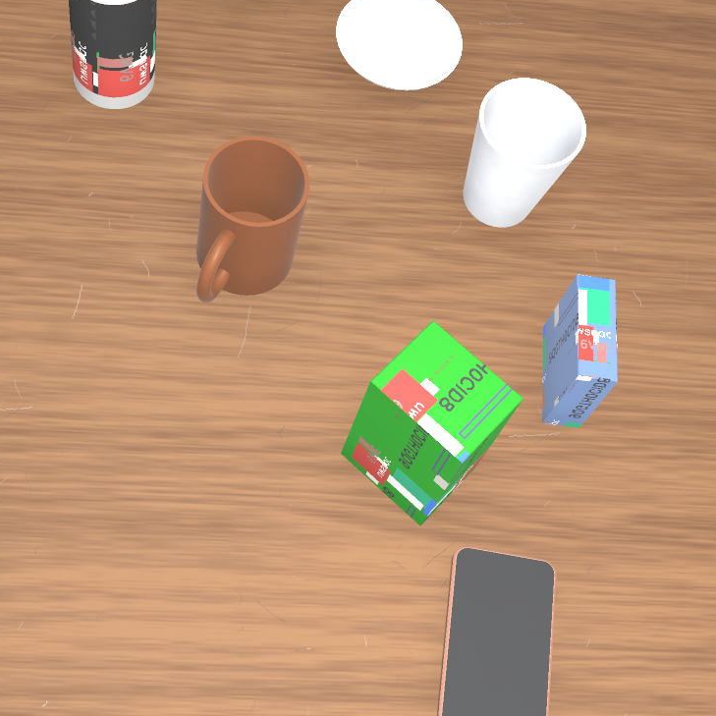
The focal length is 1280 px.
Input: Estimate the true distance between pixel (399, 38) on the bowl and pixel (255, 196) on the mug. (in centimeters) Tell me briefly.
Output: Roughly 21.1 centimeters.
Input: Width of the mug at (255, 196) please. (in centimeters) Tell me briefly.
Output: Around 6.9 centimeters across.
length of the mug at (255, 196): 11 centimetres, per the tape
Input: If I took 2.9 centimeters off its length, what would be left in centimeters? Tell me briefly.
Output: That comes to 8.1 centimeters.
